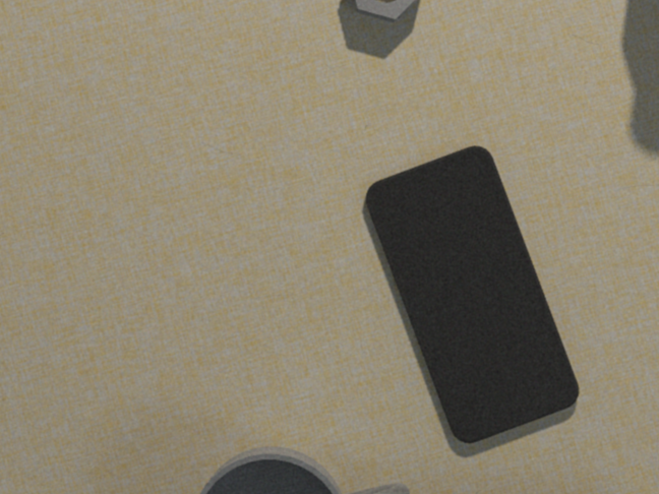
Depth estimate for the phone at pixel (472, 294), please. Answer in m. 1.63
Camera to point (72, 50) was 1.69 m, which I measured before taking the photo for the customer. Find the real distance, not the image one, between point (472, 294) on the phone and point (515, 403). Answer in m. 0.07
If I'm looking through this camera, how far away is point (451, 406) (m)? 1.68
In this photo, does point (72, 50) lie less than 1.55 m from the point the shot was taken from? no
